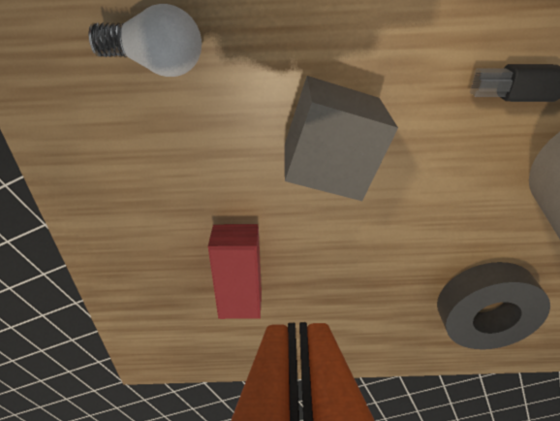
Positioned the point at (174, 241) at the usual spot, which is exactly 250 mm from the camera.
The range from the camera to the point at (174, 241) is 250 mm.
